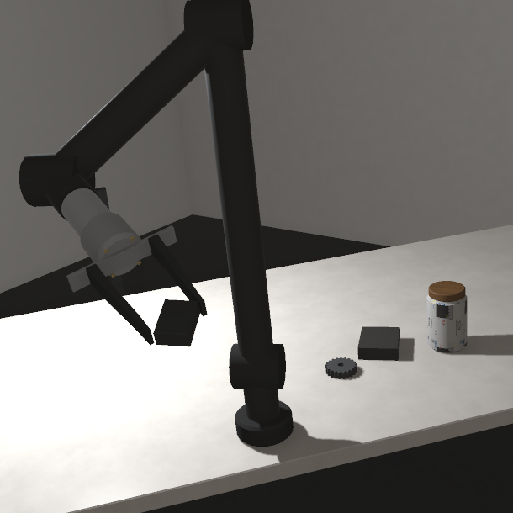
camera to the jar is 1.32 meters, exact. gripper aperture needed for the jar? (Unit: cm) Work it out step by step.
Depth = 132.0 cm (your figure)
Endpoints: (427, 317), (467, 317)
Size in pixels = 467 − 427 = 40 px
Focal length ≈ 720 px
Real size = depth × size in pixels ÷ focal length = 132.0 × 40 ÷ 720 = 7.3 cm
